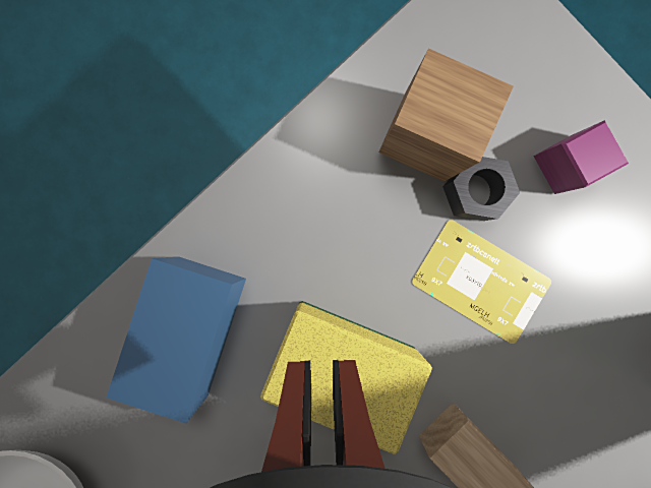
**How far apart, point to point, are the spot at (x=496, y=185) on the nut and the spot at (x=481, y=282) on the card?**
7 cm

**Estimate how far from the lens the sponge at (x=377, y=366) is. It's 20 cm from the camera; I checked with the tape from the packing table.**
20 cm

